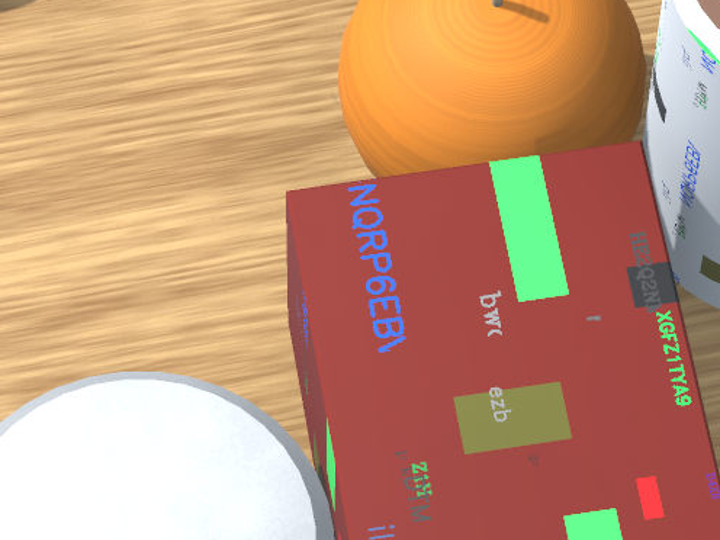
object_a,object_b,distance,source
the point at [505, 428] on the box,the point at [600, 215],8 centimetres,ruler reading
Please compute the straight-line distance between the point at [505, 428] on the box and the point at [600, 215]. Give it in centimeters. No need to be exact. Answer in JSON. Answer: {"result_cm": 8}
